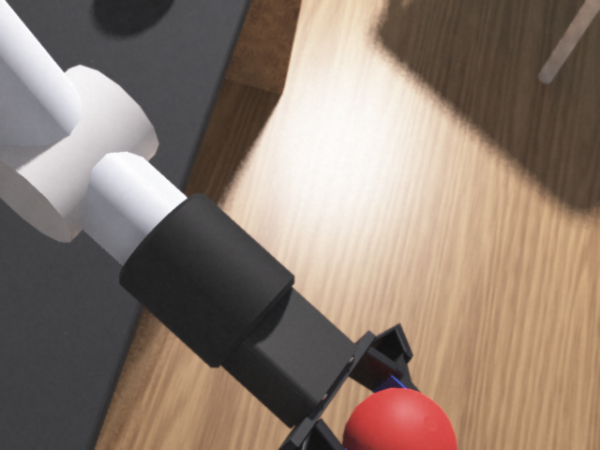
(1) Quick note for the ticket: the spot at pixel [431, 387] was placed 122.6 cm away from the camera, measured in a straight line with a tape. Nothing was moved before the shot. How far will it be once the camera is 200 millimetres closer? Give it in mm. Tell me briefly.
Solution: It works out to 1026 millimetres.
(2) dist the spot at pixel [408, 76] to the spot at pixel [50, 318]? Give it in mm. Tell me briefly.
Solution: Straight line: 1027 millimetres.
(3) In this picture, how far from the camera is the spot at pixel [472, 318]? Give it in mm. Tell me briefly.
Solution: The depth is 1281 millimetres.
